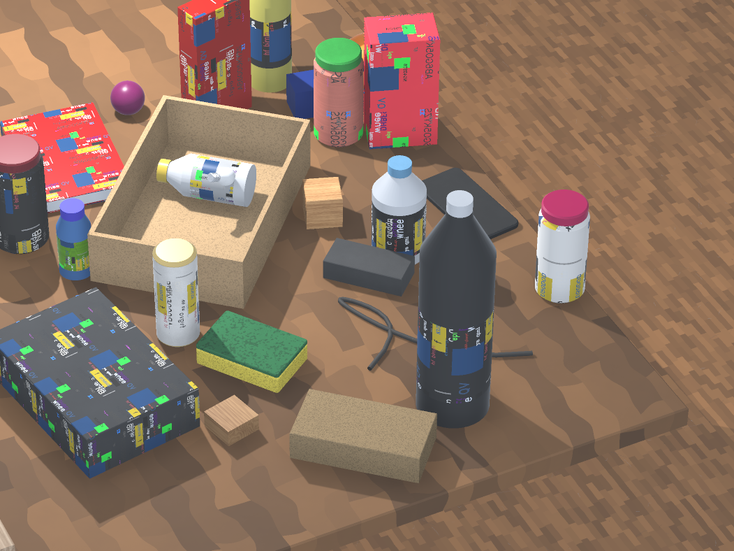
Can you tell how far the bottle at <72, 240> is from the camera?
3.61 m
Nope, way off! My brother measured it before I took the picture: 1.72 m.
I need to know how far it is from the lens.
1.72 m
